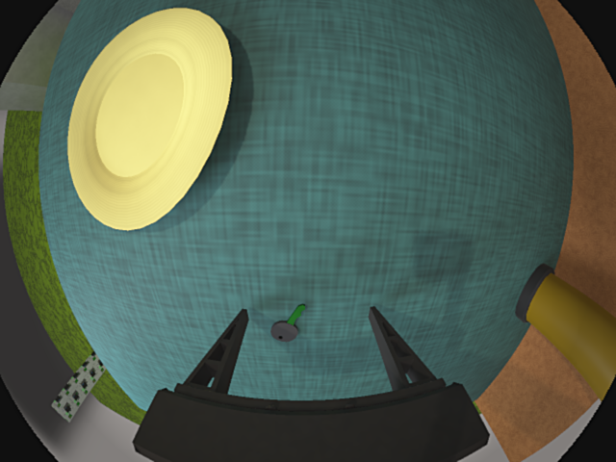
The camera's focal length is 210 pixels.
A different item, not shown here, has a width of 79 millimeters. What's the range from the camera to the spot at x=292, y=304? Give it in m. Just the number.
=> 0.152
